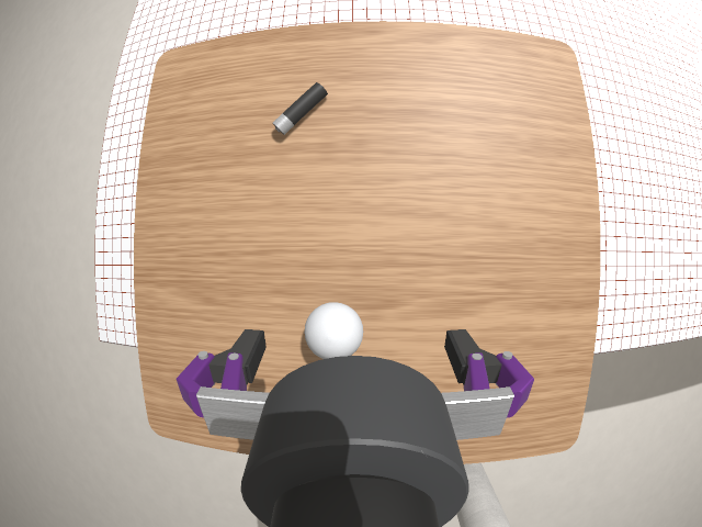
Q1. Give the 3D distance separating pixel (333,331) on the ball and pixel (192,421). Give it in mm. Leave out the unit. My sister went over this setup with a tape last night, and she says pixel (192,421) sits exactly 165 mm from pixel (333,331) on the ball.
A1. 165

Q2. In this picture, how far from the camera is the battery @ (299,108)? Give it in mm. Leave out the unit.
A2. 230

